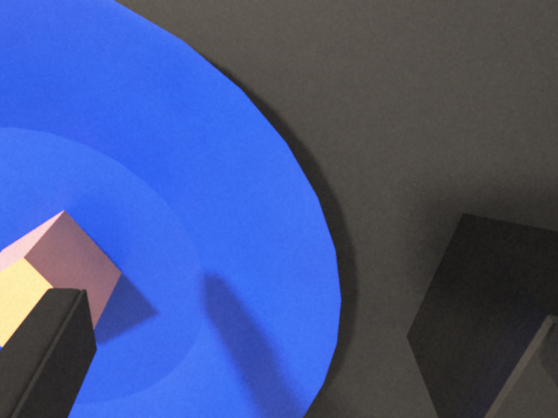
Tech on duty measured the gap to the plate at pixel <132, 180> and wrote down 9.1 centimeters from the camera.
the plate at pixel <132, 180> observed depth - 9.1 centimeters
